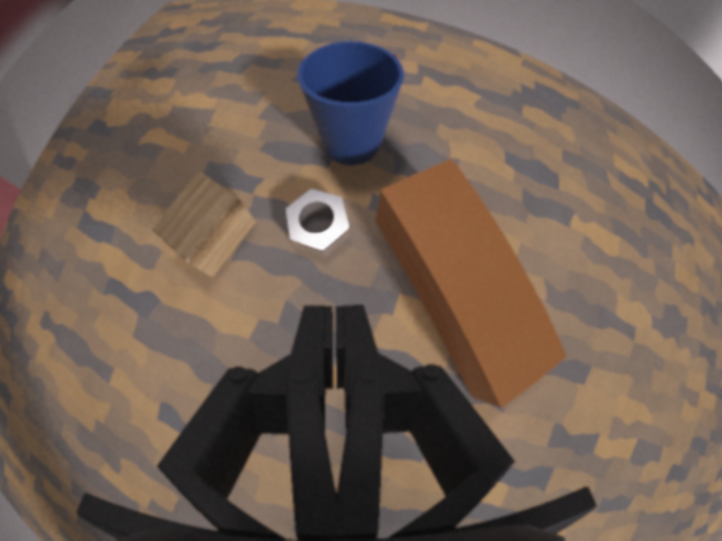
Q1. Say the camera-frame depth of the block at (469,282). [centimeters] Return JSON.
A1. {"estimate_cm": 17.1}

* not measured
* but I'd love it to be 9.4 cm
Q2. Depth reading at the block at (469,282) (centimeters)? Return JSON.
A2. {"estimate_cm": 17.1}

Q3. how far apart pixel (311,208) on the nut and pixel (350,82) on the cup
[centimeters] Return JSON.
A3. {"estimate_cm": 10.1}

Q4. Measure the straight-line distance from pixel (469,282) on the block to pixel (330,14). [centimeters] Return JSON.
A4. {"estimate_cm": 35}

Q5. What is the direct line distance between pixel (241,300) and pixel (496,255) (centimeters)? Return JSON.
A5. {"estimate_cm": 17}

